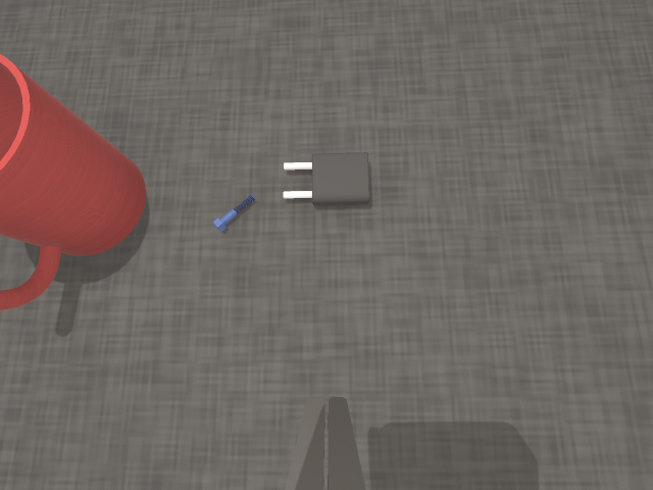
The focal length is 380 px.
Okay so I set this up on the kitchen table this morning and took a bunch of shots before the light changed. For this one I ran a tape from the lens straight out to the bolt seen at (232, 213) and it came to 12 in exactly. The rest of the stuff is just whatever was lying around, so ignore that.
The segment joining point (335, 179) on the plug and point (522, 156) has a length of 6.3 in.
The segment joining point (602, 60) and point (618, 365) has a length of 10.2 in.
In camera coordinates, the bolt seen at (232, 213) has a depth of 12 in.
